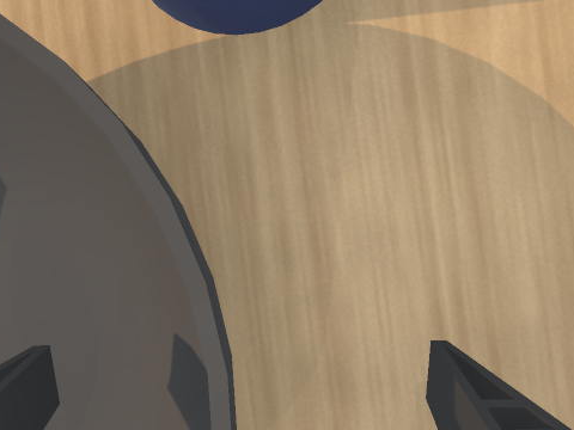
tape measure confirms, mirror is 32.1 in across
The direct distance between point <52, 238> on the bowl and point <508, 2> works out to 5 in.
